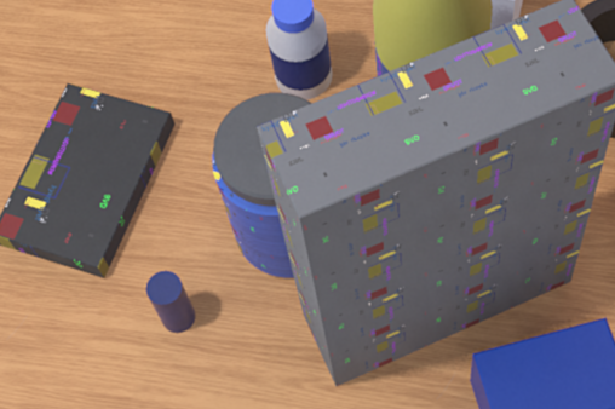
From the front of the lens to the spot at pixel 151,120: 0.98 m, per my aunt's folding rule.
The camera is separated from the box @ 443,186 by 0.678 m.
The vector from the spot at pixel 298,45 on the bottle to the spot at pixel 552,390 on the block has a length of 0.312 m.
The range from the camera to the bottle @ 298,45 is 0.934 m.
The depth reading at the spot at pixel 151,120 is 0.98 m.
